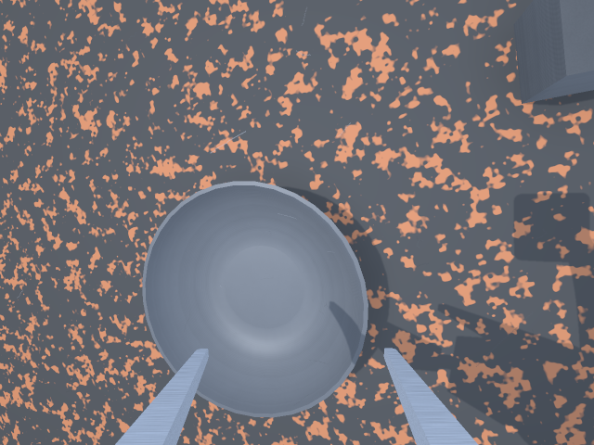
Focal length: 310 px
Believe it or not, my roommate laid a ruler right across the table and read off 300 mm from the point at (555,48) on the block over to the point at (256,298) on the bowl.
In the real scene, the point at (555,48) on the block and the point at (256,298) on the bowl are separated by 300 mm, point to point.
